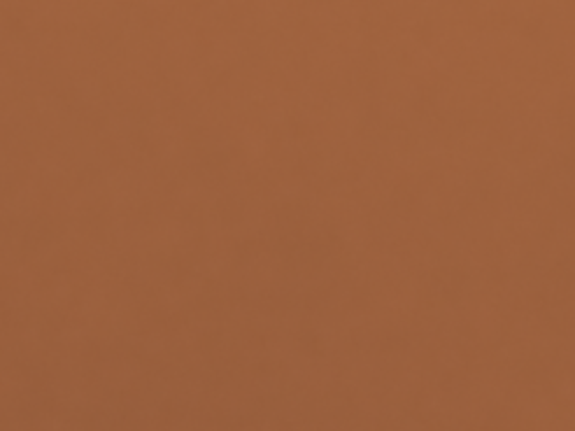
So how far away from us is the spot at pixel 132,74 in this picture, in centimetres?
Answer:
around 60.8 cm
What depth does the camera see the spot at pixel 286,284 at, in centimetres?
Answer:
around 62.8 cm
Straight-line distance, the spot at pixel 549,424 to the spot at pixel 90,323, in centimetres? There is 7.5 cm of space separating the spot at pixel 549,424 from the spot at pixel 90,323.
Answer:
7.5 cm
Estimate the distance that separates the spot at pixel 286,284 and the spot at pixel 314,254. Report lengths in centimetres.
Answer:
around 0.7 cm
